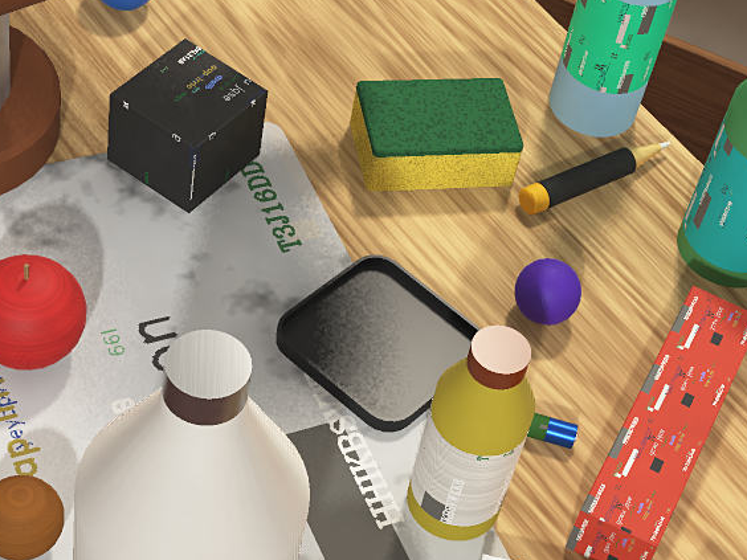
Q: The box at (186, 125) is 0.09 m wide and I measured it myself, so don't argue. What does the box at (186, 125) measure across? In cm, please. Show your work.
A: Physical size ~ 9.0 cm (your figure)
So the width is 9.0 cm.
